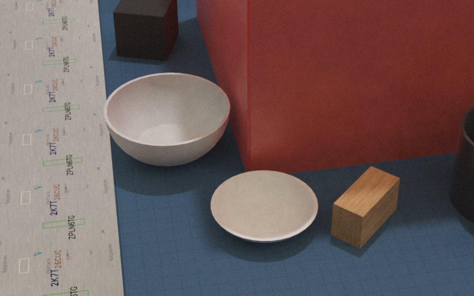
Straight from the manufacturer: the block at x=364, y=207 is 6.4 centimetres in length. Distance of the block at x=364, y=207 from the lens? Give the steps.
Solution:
Actual span = 6.4 cm (your figure)
Endpoints: (336, 237), (393, 175)
Span in the image = √((393 - 336)² + (237 - 175)²) = 84 px
Focal length ≈ 990 px
Distance from the camera = focal length × actual span / span in the image = 990 × 6.4 / 84 = 75.4 cm
